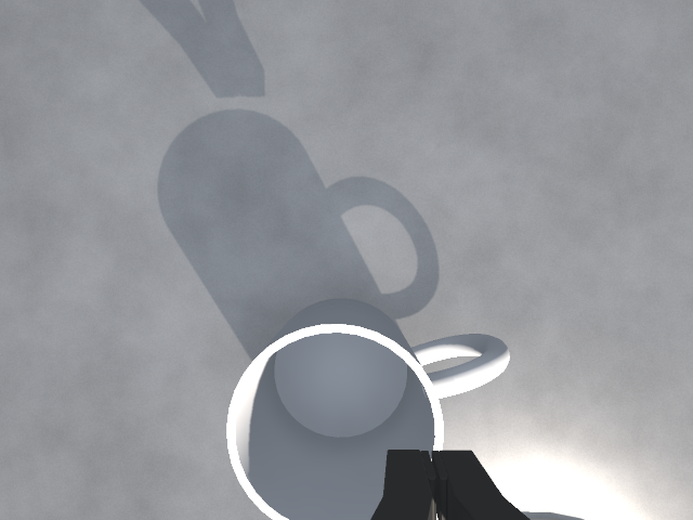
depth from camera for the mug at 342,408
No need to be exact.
Depth: 28 cm.
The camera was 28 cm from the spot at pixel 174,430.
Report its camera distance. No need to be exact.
That's 28 cm.
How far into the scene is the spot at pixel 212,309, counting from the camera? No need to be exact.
The depth is 28 cm.
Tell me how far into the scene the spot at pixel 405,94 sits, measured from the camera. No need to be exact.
That's 28 cm.
